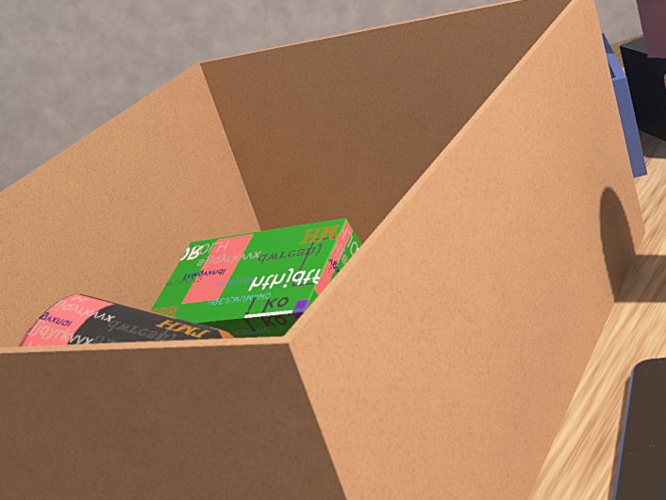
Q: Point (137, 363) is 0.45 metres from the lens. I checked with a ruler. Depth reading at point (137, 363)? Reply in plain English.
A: The depth is 0.45 metres.
